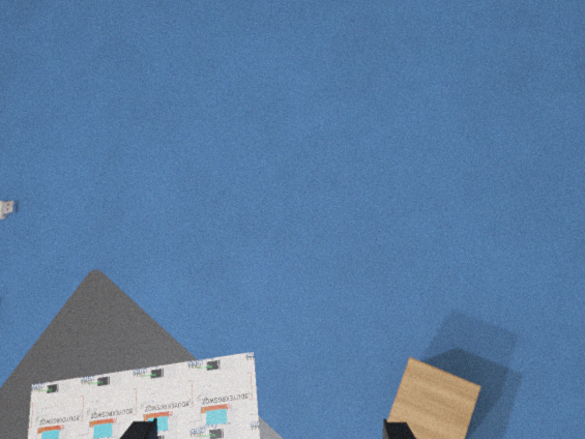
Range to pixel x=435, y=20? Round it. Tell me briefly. Roughly 47 centimetres.
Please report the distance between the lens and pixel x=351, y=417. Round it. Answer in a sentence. The depth is 40 centimetres.
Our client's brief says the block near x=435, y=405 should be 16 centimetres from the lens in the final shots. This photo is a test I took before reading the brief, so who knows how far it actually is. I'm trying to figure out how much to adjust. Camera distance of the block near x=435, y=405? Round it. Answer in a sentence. It's about 33 centimetres away.
